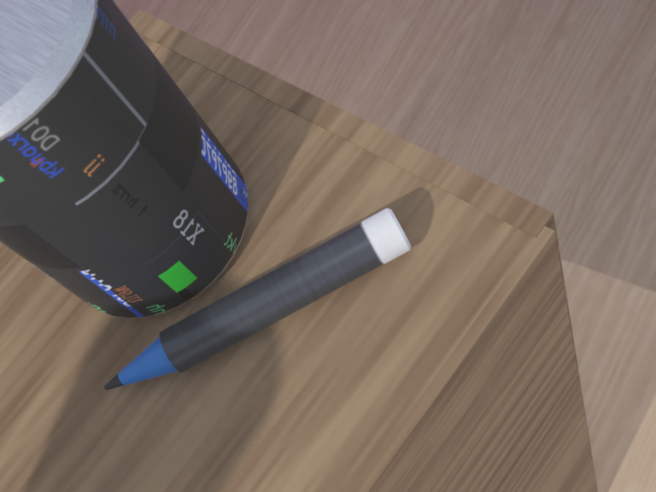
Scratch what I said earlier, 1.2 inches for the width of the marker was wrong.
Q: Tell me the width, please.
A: 0.6 inches.
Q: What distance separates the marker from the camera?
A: 10.5 inches.
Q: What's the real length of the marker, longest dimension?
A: 4.4 inches.
